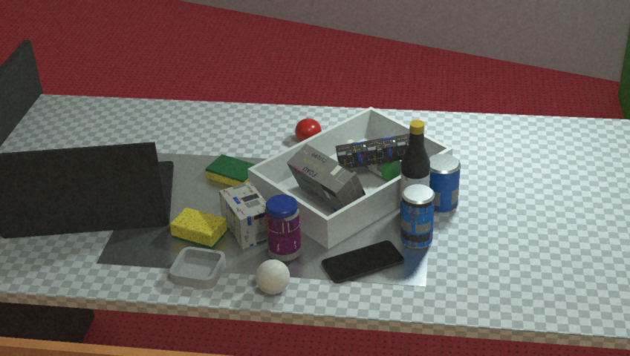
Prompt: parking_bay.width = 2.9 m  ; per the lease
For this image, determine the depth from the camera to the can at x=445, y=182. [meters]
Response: 1.94 m

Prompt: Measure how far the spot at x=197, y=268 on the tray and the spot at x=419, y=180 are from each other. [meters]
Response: 0.49 m

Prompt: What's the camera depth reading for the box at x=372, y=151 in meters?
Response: 2.04 m

